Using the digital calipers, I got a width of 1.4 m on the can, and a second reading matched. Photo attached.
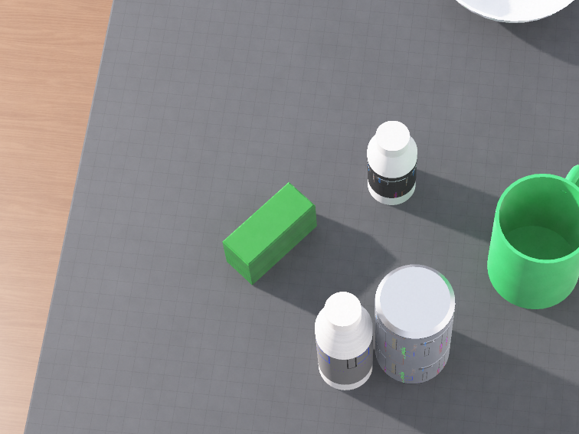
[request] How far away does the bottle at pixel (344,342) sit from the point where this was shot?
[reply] 1.28 m or so.
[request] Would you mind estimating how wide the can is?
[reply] It looks closer to 0.06 m, so I'd double-check that 1.4 m.
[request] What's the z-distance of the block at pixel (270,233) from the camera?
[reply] It's roughly 1.38 m from the lens.
